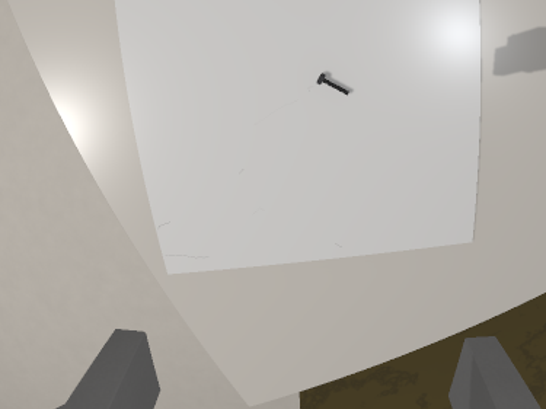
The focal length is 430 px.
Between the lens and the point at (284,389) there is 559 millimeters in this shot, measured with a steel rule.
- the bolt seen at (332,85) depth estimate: 395 millimeters.
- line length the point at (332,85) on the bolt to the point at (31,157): 1432 millimeters.
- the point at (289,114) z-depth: 414 millimeters.
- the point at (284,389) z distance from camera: 559 millimeters.
